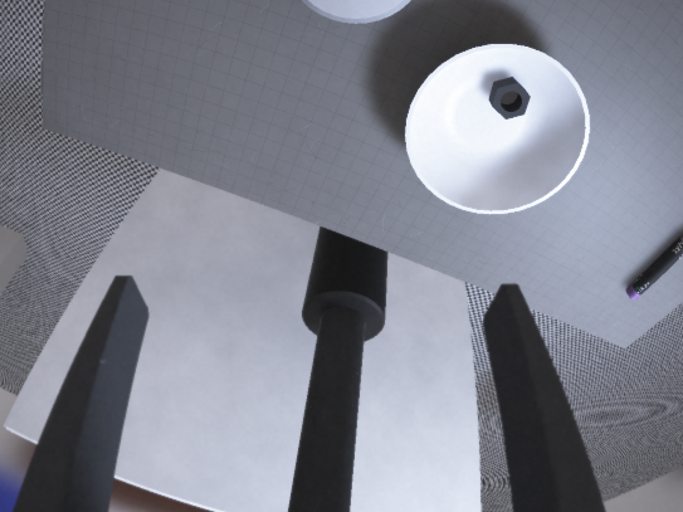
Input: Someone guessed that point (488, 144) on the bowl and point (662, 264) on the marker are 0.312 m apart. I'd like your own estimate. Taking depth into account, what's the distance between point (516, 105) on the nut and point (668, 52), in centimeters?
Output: 14
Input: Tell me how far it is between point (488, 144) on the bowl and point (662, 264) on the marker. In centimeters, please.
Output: 24
